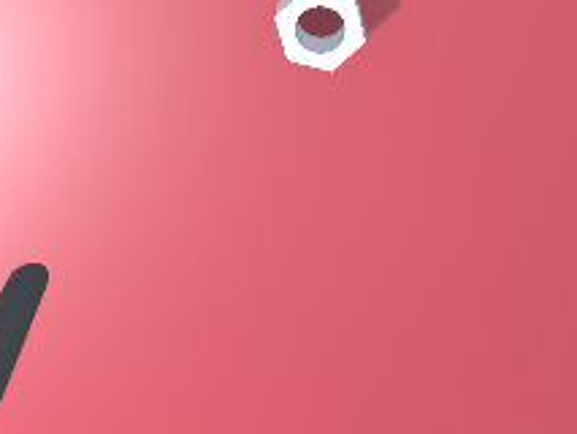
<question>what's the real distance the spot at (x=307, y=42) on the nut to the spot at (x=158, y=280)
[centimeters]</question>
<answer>9.2 centimetres</answer>
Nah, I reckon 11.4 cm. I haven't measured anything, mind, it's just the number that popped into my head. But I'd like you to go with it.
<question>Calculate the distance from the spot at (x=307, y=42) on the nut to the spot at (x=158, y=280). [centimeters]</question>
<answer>9.2 centimetres</answer>
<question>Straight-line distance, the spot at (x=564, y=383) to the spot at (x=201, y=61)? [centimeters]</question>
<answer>15.8 centimetres</answer>
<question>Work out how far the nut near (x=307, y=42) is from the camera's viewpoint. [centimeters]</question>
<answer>20.6 centimetres</answer>
